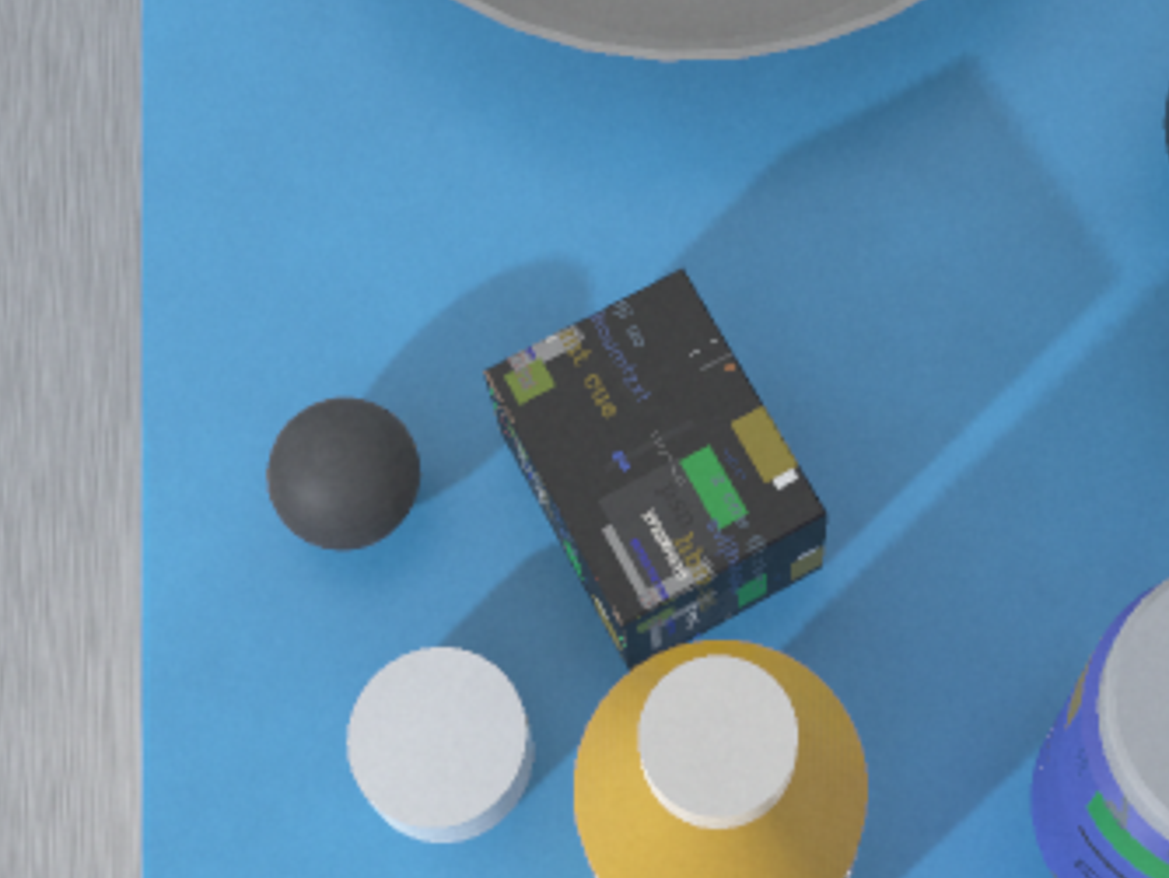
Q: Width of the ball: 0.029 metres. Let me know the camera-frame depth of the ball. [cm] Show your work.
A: True size ≈ 2.9 cm (as stated)
Edge pixels: (267, 472), (418, 472)
Size in pixels = 418 − 267 = 151 px
Focal length ≈ 2470 px
Distance from the camera = focal length × true size ÷ size in pixels = 2470 × 2.9 ÷ 151 = 47.4 cm
